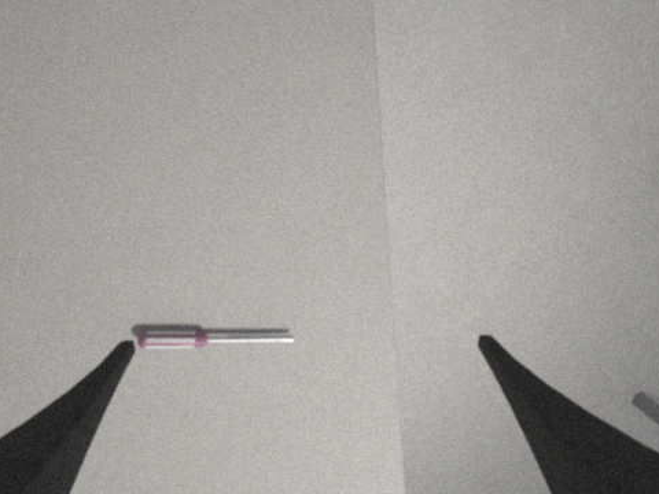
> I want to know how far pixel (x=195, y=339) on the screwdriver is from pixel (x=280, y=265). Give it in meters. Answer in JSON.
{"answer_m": 0.084}
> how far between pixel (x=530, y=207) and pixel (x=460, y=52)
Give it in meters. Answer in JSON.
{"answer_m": 0.597}
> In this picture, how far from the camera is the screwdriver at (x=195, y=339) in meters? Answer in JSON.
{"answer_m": 0.302}
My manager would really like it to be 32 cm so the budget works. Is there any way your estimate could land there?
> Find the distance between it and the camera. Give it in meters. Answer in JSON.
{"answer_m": 0.302}
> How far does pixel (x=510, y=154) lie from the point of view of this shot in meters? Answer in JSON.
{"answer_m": 1.239}
